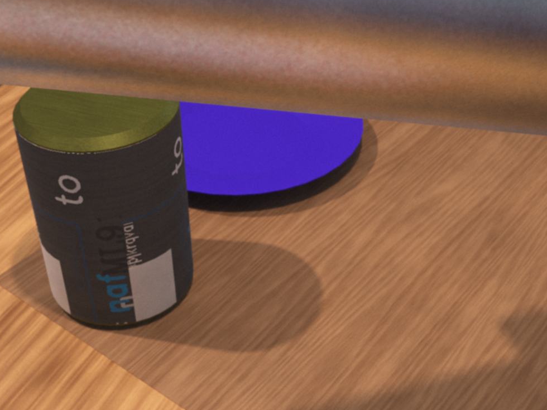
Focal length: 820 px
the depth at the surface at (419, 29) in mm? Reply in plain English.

The surface at (419, 29) is at a depth of 175 mm.

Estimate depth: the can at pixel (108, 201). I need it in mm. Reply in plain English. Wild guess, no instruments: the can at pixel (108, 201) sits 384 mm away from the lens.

The can at pixel (108, 201) is at a depth of 353 mm.

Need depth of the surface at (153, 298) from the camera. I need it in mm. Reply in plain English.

Seen from the camera, the surface at (153, 298) lies at a depth of 396 mm.

